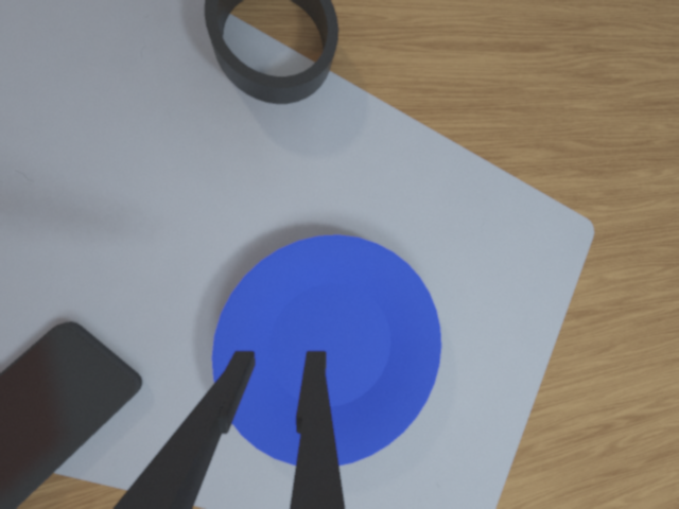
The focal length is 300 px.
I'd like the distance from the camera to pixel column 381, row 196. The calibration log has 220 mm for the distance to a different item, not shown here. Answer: 251 mm
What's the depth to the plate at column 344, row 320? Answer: 241 mm
